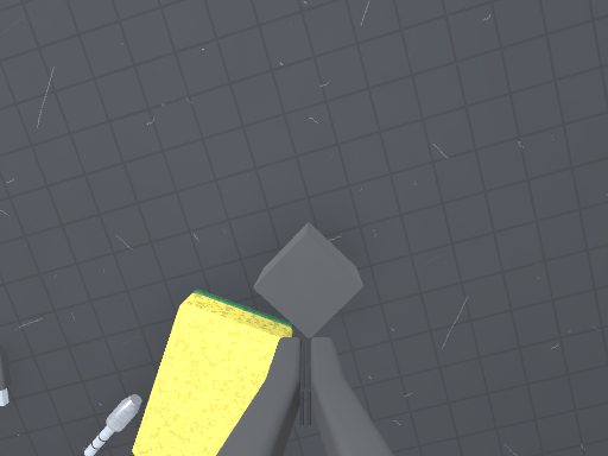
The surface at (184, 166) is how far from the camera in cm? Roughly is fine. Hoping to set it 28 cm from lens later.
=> 23
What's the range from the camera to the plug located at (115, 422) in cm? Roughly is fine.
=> 25
